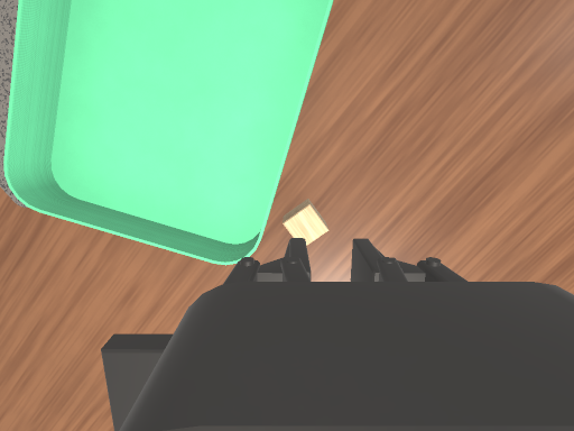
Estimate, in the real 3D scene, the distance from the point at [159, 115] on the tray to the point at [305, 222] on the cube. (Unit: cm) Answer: 14 centimeters.
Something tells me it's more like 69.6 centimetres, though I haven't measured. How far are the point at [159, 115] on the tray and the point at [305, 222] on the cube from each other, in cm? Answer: 14 centimeters.
